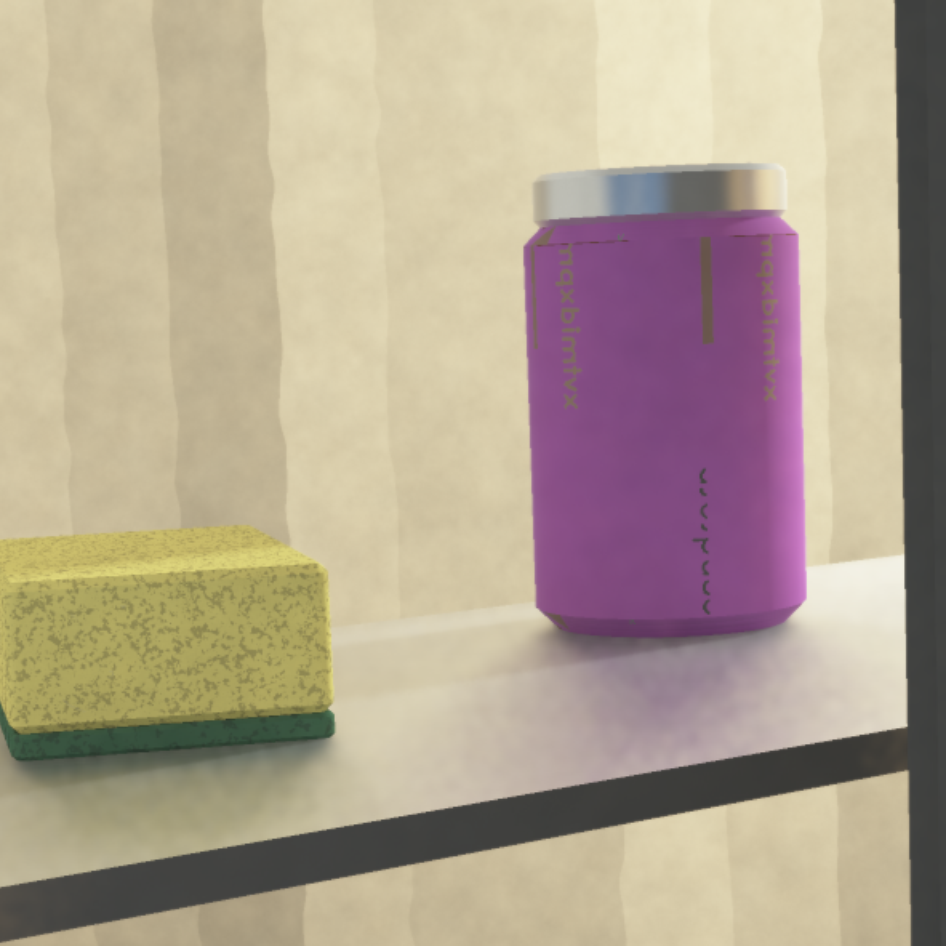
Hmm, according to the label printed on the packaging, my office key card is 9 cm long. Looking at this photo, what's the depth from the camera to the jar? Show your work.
Physical span ≈ 13.0 cm
Edge pixels: (658, 165), (674, 635)
Apparent span = √((674 − 658)² + (635 − 165)²) = 470 px
Focal length ≈ 2630 px
Depth = focal length × physical span ÷ apparent span = 2630 × 13.0 ÷ 470 = 72.7 cm
